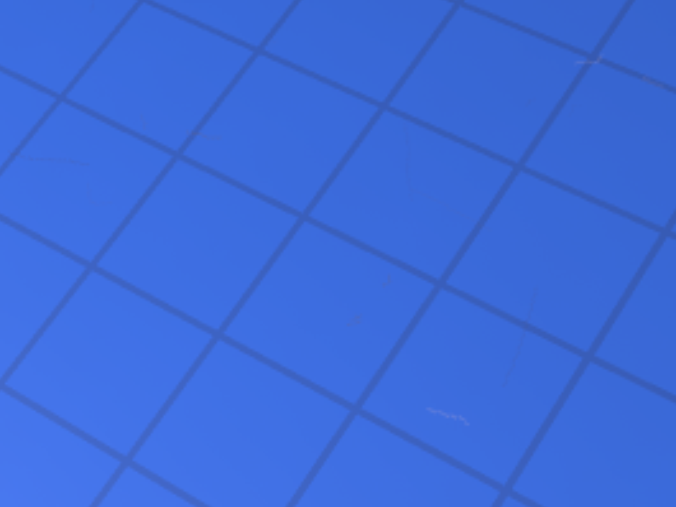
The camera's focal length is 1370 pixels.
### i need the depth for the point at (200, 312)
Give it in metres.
0.416

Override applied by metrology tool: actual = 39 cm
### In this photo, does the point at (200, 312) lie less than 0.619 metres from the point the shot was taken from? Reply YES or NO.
YES

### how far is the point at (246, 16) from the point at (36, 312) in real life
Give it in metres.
0.121

